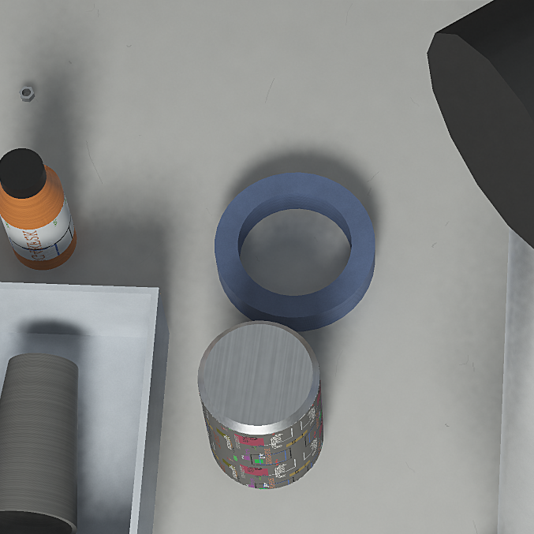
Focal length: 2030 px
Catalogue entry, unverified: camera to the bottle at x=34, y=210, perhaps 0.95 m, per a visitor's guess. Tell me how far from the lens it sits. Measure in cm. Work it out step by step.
Actual size ≈ 4.3 cm
Edges: (2, 219), (65, 198)
Size in the image = √((65 - 2)² + (219 - 198)²) = 66 px
Depth = focal length × actual size / size in the image = 2030 × 4.3 / 66 = 132.3 cm
